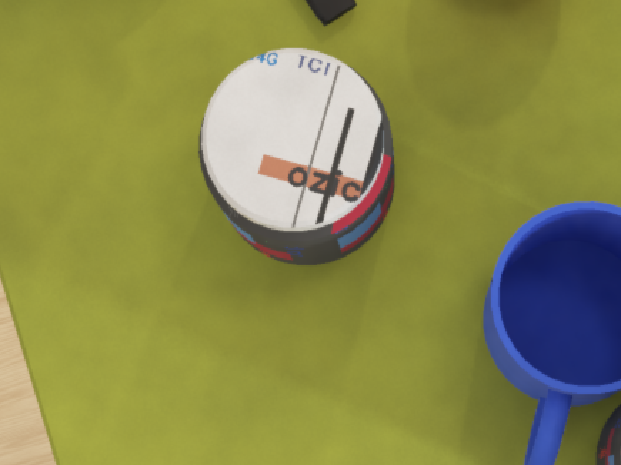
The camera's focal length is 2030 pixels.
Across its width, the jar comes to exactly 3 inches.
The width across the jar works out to 3 inches.
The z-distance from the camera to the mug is 34.6 inches.
